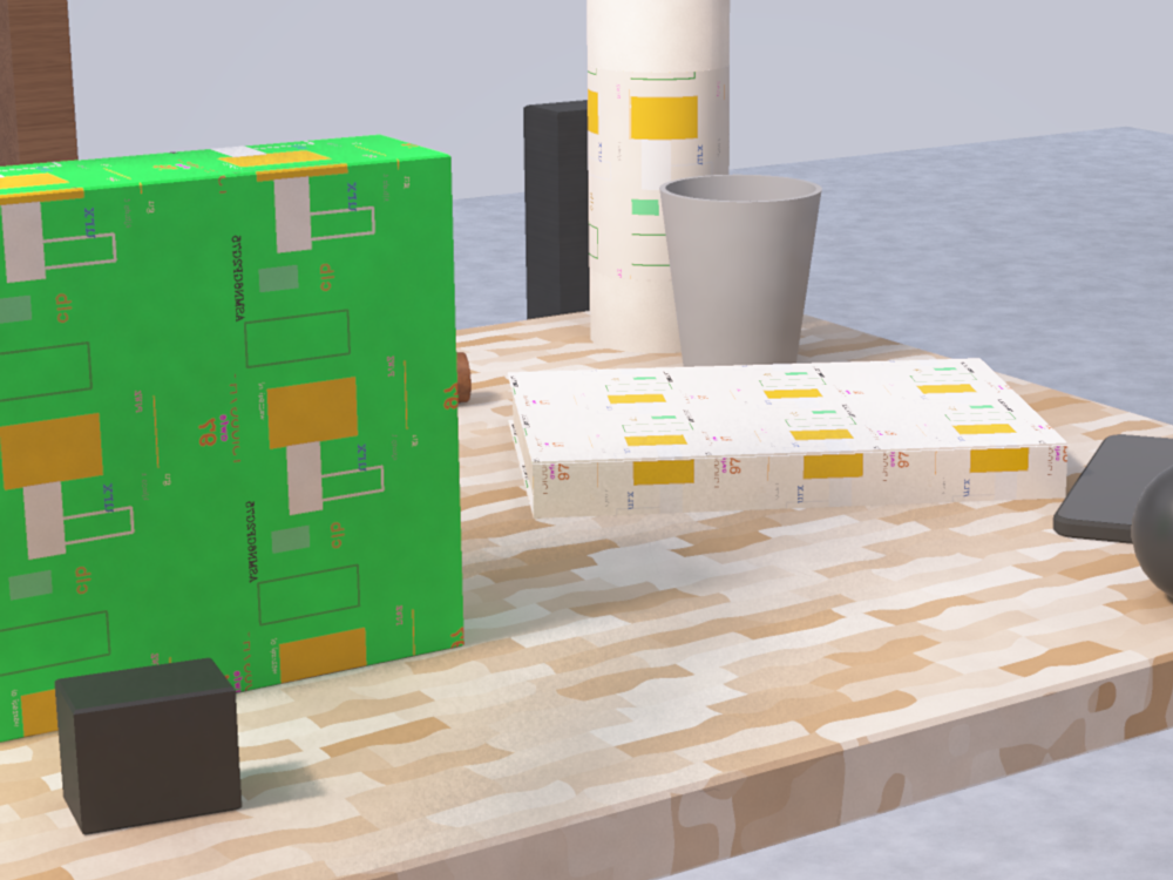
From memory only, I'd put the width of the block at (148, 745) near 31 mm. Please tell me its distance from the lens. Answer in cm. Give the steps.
Physical size ≈ 5.3 cm
Edges: (60, 758), (237, 733)
Size in pixels = sqrt((237 - 60)^2 + (758 - 733)^2) = 179 px
Focal length ≈ 2550 px
Depth = focal length * physical size / size in pixels = 2550 * 5.3 / 179 = 75.5 cm
